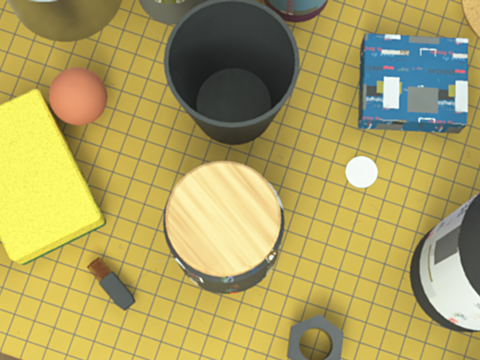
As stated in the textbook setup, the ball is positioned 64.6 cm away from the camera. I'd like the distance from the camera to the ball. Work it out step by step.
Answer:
Depth ≈ 64.6 cm (as stated)
There's nothing to calculate: the depth is 64.6 cm.
